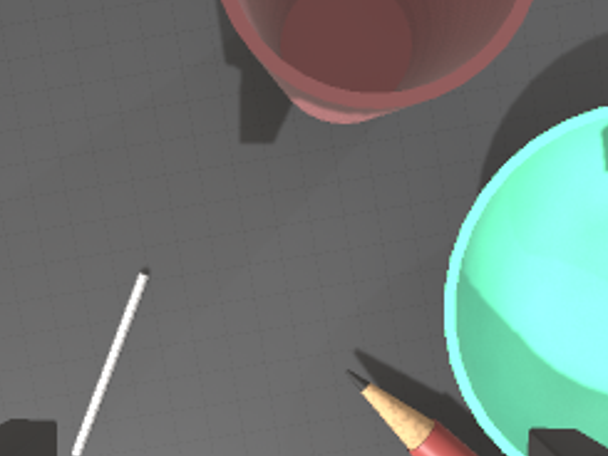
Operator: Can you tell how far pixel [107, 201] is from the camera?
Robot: Depth: 25.1 cm.
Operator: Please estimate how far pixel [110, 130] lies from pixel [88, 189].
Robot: Close to 2 cm.
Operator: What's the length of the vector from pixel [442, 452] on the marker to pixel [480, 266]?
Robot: 5.8 cm or so.
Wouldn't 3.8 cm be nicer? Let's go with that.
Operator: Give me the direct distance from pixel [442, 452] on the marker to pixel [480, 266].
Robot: Somewhere around 5.8 cm.
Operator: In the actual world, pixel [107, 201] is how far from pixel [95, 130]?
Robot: They're about 2.3 cm apart.
